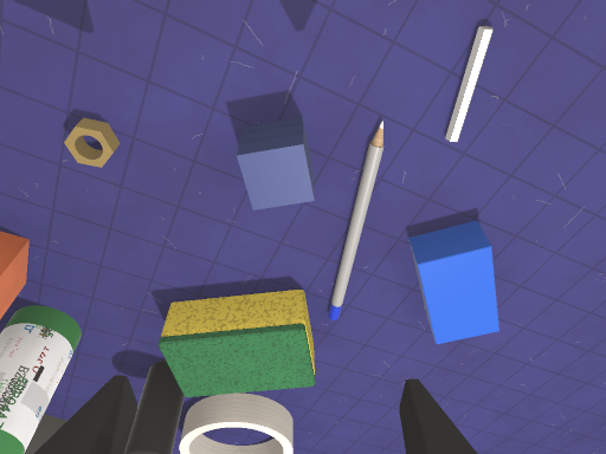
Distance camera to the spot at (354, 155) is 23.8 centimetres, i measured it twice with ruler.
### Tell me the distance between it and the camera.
23.8 centimetres.

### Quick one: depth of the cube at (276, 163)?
20.5 centimetres.

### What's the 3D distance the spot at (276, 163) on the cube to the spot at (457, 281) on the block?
13.4 centimetres.

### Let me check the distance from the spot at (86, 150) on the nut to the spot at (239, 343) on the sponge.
14.2 centimetres.

